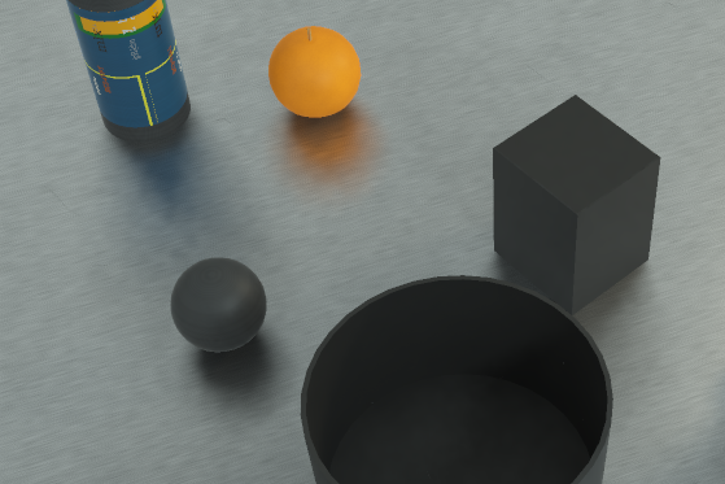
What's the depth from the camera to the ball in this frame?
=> 872 mm
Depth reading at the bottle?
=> 942 mm
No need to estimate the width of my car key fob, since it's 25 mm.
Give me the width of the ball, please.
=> 58 mm
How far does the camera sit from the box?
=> 859 mm
